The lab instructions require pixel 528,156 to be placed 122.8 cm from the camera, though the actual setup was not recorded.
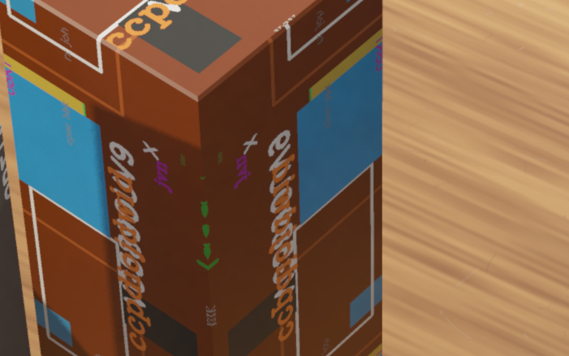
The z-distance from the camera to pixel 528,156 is 97.3 cm.
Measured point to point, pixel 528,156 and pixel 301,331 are 18.3 cm apart.
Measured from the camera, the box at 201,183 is 73.4 cm away.
